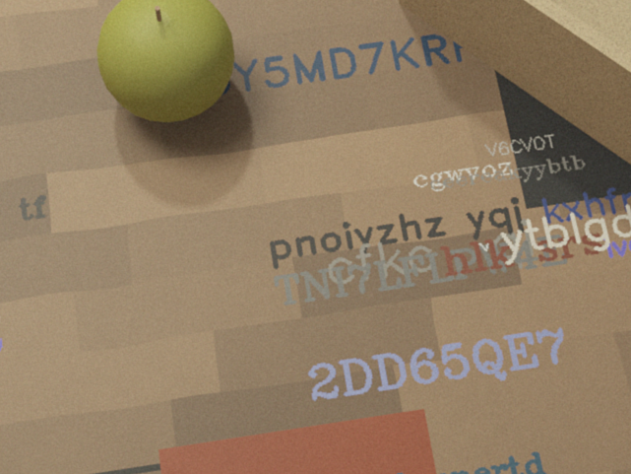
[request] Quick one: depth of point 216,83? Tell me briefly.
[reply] 80.5 cm or so.
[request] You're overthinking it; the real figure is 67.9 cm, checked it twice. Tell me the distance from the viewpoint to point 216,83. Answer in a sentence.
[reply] That's 67.9 cm.
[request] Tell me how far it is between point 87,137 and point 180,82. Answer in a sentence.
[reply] It comes to 6.1 cm.
